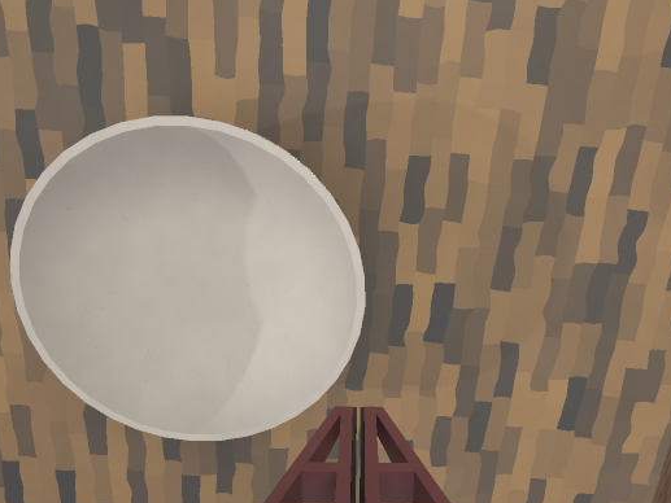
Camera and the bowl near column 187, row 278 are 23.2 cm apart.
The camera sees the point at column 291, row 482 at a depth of 10.3 cm.
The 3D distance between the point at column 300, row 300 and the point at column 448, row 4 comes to 12.8 cm.
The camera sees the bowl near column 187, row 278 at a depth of 23.2 cm.
